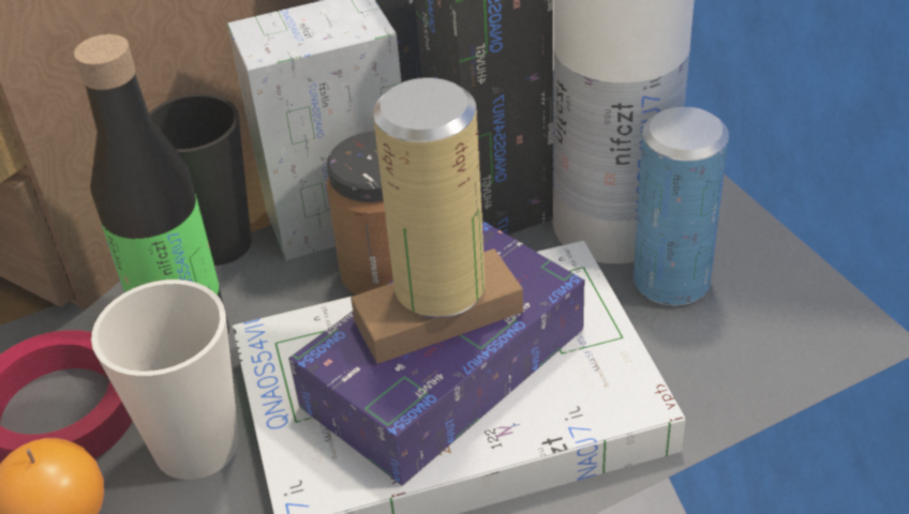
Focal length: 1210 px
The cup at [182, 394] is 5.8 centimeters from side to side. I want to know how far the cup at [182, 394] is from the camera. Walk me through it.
Actual size ≈ 5.8 cm (your figure)
Edge pixels: (125, 407), (228, 350)
Size in the image = √((228 − 125)² + (407 − 350)²) = 118 px
Depth = focal length × actual size ÷ size in the image = 1210 × 5.8 ÷ 118 = 59.5 cm
